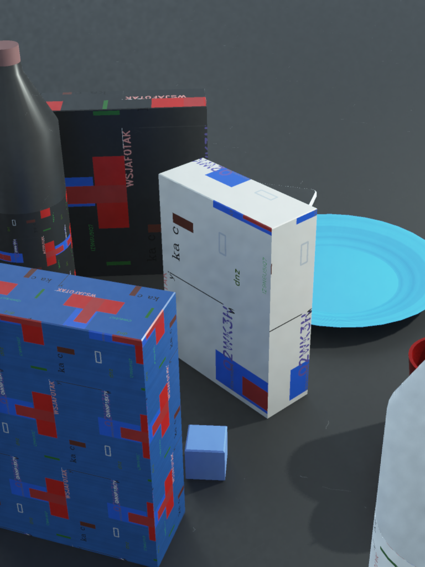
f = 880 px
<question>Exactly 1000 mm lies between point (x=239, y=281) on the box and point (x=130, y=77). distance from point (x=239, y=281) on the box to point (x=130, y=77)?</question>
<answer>That's given as 1000 mm.</answer>
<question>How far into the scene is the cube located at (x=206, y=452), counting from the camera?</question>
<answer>Depth: 741 mm.</answer>
